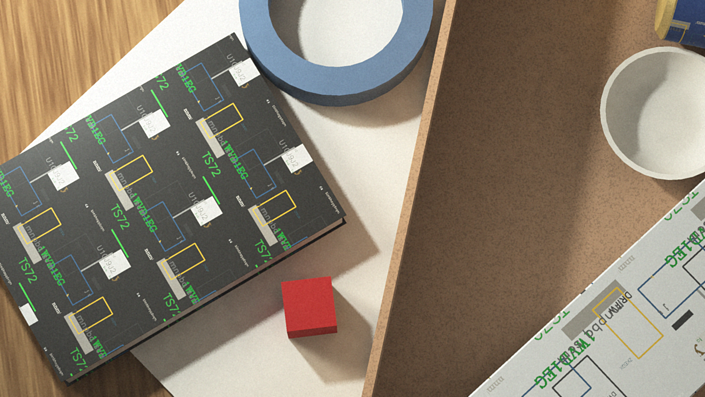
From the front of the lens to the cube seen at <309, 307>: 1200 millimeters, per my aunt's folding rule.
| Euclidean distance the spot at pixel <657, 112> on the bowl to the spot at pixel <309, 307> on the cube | 274 millimeters |
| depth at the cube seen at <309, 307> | 1200 millimeters |
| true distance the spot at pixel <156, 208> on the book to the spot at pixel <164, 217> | 8 millimeters |
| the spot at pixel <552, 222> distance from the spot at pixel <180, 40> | 285 millimeters |
